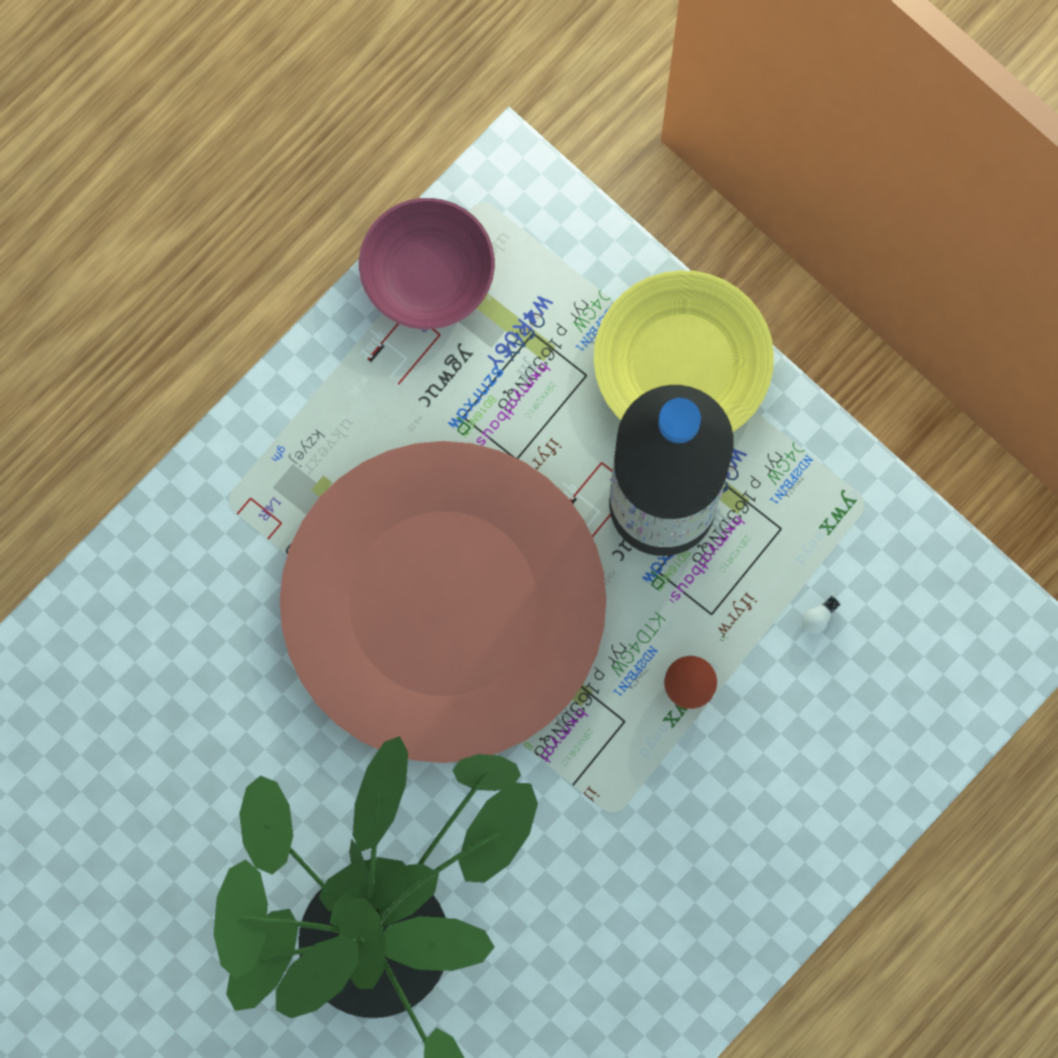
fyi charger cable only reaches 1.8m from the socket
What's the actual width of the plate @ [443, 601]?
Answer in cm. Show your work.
Distance from the camera ≈ 272.2 cm
Edges: (328, 716), (556, 487)
Apparent size = √((556 − 328)² + (716 − 487)²) = 323 px
Focal length ≈ 3370 px
Actual size = distance from the camera × apparent size / focal length = 272.2 × 323 / 3370 = 26.1 cm
